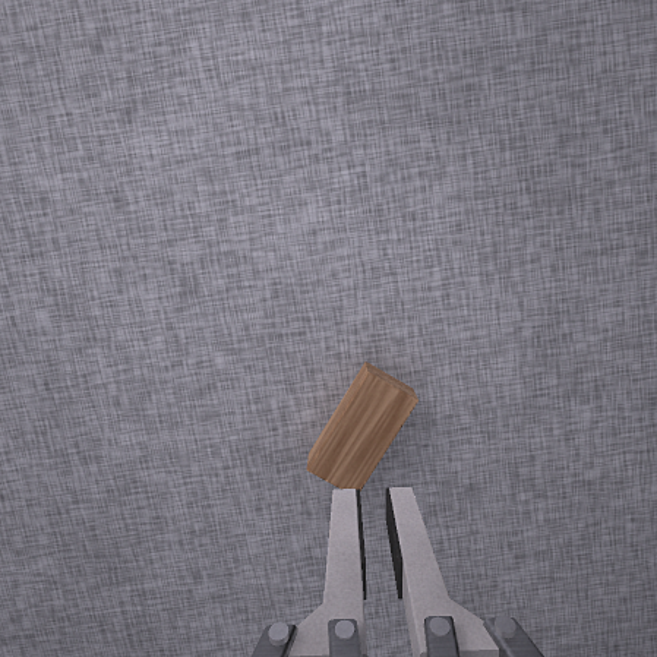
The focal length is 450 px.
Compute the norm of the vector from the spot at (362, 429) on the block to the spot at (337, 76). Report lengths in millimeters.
Looks like 189 millimeters.
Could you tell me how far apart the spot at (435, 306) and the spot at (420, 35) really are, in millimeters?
Roughly 144 millimeters.
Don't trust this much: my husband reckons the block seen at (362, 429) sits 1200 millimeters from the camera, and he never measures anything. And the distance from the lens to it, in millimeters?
About 246 millimeters from the camera.
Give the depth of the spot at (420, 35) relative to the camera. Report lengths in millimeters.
About 223 millimeters.
